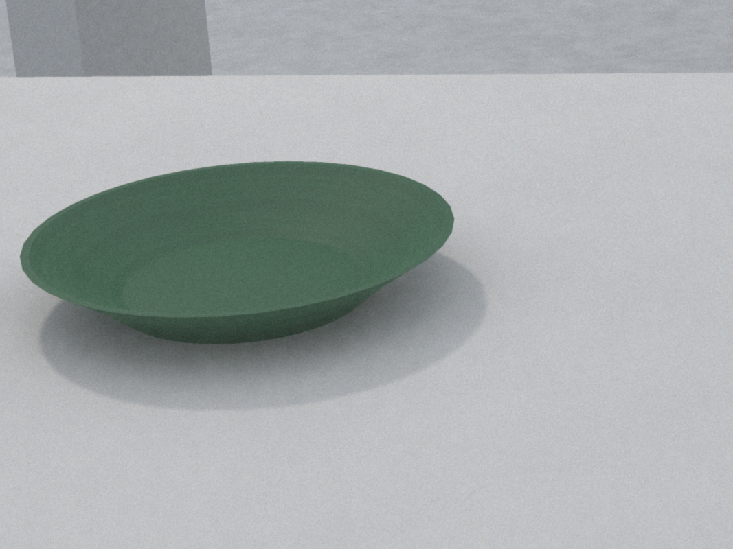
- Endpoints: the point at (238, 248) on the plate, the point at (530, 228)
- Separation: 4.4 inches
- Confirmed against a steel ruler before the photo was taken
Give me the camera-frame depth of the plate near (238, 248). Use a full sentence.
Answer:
The camera is separated from the plate near (238, 248) by 27.9 inches.
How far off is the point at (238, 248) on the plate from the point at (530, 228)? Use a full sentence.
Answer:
The straight-line distance between the point at (238, 248) on the plate and the point at (530, 228) is 4.4 inches.
